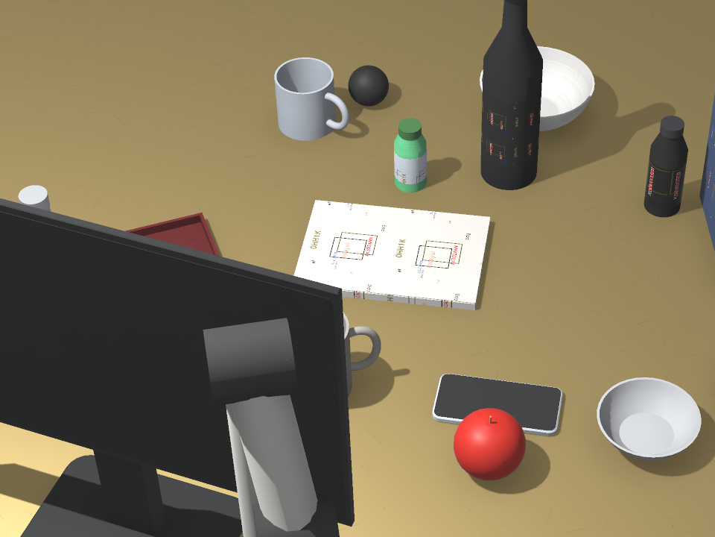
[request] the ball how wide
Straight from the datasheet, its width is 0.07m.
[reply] 0.07m
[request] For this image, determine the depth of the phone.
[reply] 2.53m
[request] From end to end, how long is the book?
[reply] 0.3m
